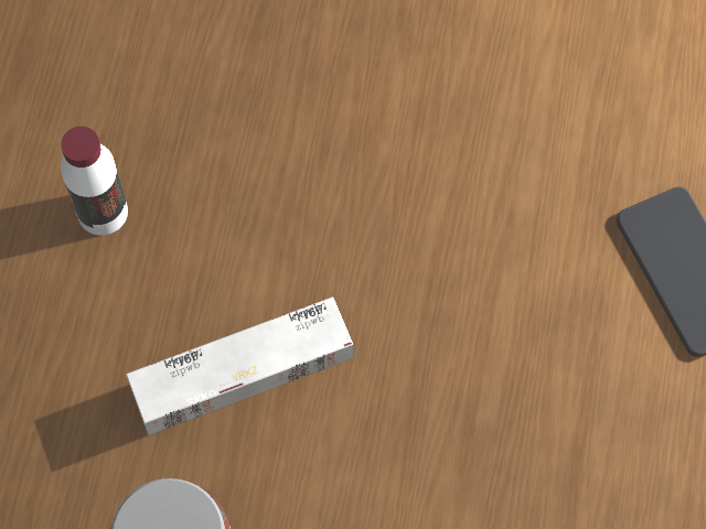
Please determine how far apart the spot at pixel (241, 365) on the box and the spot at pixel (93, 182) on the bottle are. 0.6 feet
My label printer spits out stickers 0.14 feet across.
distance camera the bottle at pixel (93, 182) 4.5 feet
